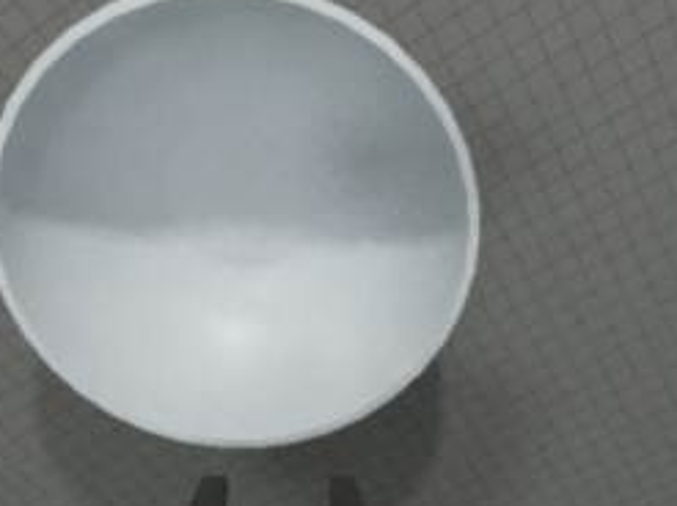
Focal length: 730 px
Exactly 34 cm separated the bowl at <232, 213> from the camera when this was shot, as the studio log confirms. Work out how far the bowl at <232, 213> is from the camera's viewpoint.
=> According to the information above, 34 cm.
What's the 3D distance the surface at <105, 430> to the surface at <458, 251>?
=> 22.1 cm
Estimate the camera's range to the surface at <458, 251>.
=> Depth: 29 cm.
